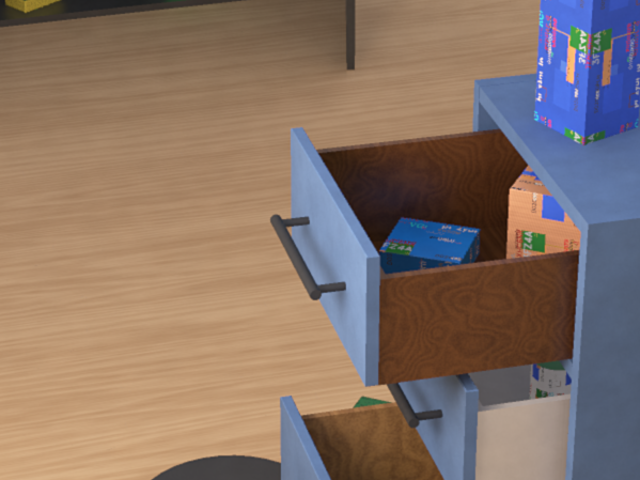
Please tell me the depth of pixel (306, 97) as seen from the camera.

3.71 meters

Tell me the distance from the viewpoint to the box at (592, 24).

2.05 meters

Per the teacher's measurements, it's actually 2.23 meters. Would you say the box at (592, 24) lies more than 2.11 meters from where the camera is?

Yes

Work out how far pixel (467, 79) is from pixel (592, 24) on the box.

1.87 meters

